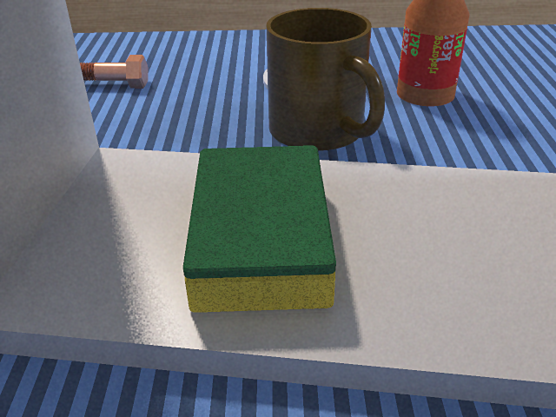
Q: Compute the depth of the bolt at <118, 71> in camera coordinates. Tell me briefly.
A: The camera is 50.3 centimetres from the bolt at <118, 71>.
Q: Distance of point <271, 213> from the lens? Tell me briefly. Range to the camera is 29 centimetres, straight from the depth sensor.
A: From what you told me, 29 centimetres.
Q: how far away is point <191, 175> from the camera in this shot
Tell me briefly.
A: The depth is 37.1 centimetres.
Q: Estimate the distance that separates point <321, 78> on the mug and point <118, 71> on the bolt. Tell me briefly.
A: Straight line: 20.6 centimetres.
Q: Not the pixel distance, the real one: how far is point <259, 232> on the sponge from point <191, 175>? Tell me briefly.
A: It comes to 10.8 centimetres.
